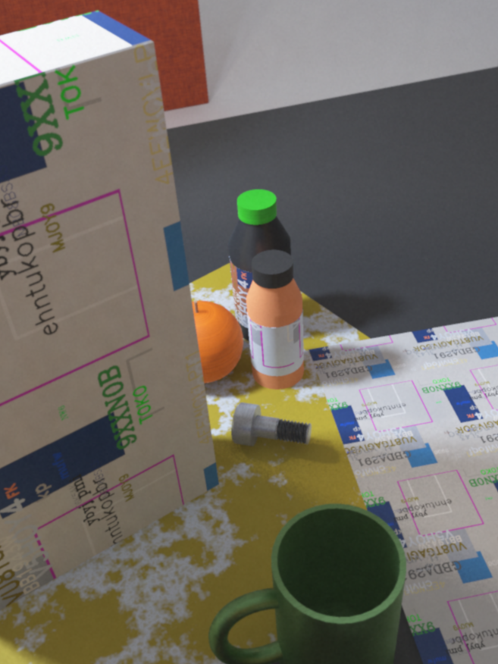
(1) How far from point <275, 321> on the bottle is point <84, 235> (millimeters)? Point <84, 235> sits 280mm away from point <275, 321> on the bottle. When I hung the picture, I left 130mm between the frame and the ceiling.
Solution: 280mm
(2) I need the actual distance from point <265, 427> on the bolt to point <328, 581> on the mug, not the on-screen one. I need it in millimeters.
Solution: 168mm
